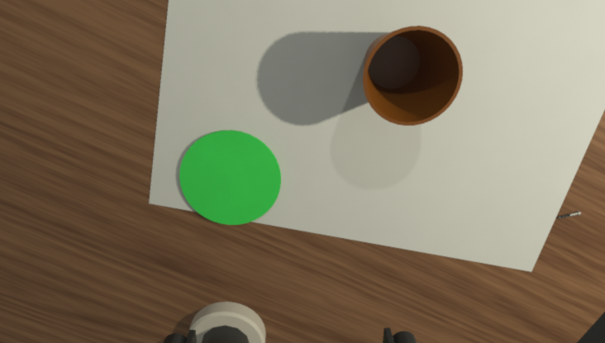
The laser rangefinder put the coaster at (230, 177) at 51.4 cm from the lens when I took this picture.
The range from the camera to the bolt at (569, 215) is 53.8 cm.
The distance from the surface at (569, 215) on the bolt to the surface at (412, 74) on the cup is 25.1 cm.
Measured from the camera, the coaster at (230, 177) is 51.4 cm away.
